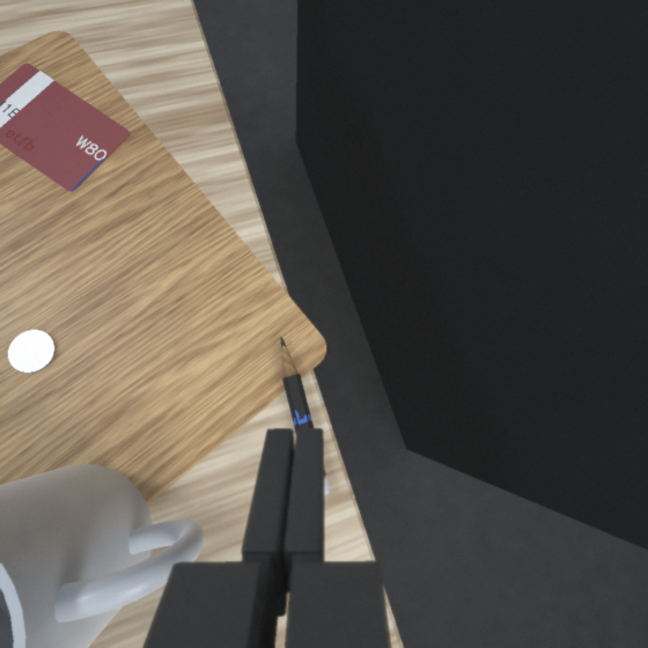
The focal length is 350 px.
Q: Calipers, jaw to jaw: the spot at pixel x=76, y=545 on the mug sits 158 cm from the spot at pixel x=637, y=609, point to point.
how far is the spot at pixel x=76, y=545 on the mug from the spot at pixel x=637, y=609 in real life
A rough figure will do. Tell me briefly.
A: 158 cm, as you mentioned.
